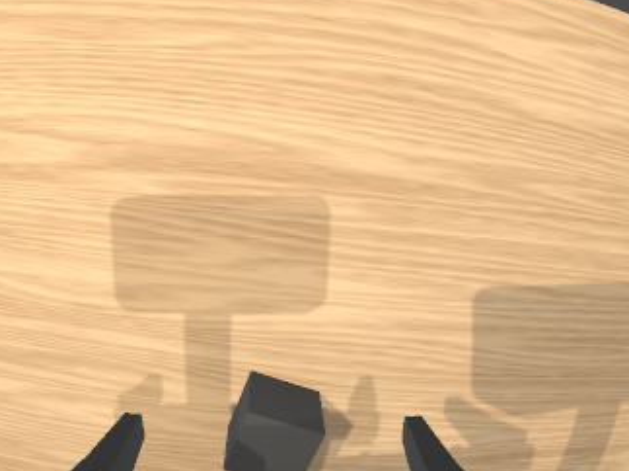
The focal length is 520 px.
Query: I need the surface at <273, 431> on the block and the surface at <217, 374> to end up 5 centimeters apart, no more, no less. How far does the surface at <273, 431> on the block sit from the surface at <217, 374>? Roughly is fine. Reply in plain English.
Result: Straight-line distance, the surface at <273, 431> on the block to the surface at <217, 374>: 4 centimeters.
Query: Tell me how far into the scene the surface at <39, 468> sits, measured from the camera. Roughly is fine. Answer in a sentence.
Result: The z-distance from the camera to the surface at <39, 468> is 21 centimeters.
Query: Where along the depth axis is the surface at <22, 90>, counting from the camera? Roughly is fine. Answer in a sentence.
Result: The surface at <22, 90> sits 17 centimeters from the camera.
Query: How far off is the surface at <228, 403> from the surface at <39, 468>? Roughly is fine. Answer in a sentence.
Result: The Euclidean distance from the surface at <39, 468> to the surface at <228, 403> measures 11 centimeters.
